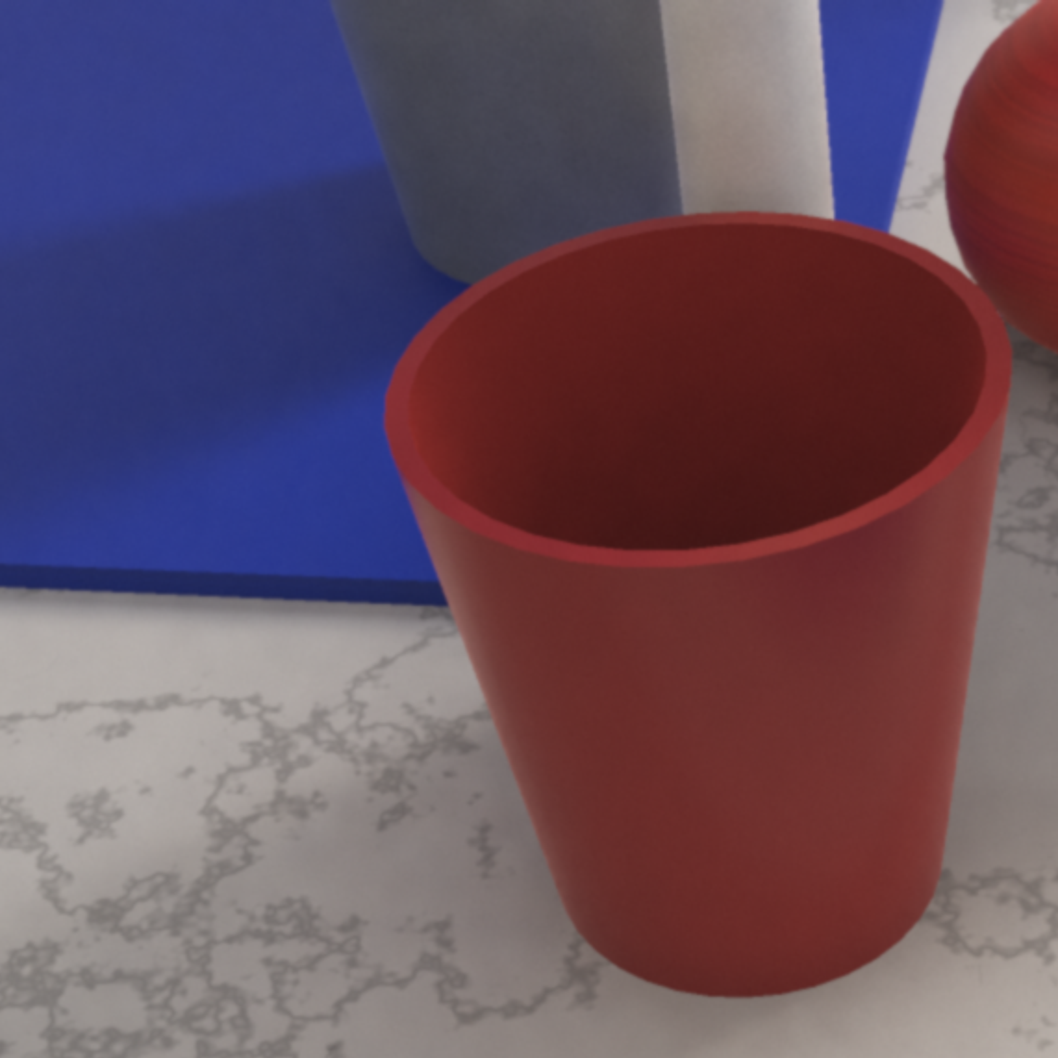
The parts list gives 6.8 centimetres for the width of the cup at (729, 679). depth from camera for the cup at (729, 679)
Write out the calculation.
Actual size = 6.8 cm (your figure)
Opposite edges: (432, 559), (973, 636)
Apparent size = √((973 − 432)² + (636 − 559)²) = 546 px
Focal length ≈ 2760 px
Depth = focal length × actual size ÷ apparent size = 2760 × 6.8 ÷ 546 = 34.4 cm
